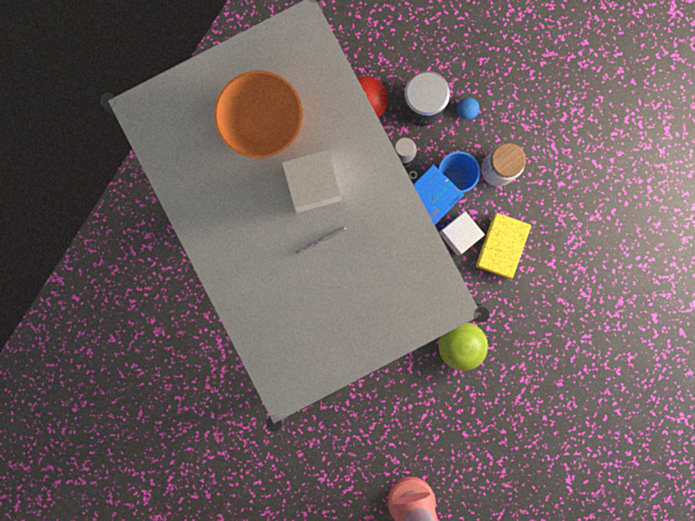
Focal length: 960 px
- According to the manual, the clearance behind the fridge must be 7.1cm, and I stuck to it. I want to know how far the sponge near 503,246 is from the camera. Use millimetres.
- The depth of the sponge near 503,246 is 1647 mm.
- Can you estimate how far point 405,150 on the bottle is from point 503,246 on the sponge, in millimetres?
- Straight-line distance, point 503,246 on the sponge to point 405,150 on the bottle: 238 mm.
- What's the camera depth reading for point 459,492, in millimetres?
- The camera is separated from point 459,492 by 1662 mm.
